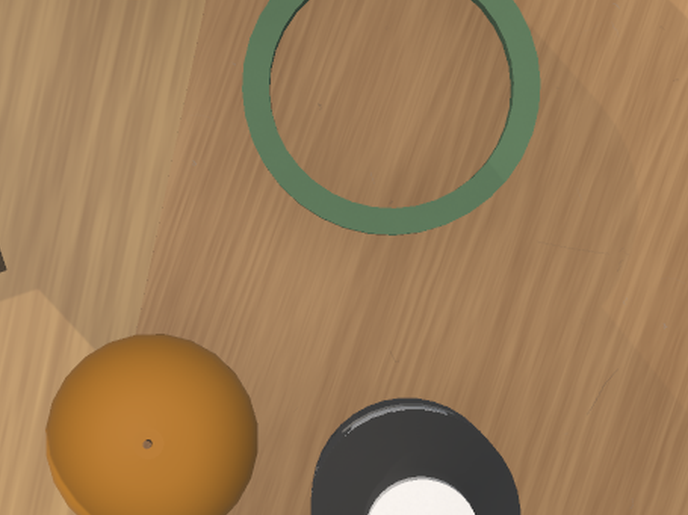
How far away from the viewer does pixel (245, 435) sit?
I'd estimate 1.4 m.
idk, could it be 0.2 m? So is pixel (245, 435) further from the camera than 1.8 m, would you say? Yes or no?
No
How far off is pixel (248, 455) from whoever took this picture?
The camera is 1.4 m from pixel (248, 455).
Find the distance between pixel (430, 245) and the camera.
Roughly 1.4 m from the viewpoint.
